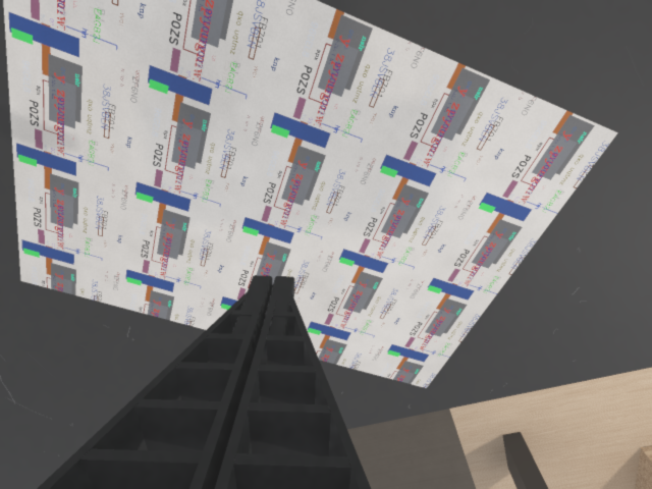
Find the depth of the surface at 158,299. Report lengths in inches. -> 9.5 inches
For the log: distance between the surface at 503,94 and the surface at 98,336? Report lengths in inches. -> 11.8 inches
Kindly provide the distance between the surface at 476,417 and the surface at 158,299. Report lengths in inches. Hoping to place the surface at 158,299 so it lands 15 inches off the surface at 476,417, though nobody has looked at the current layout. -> 73.1 inches
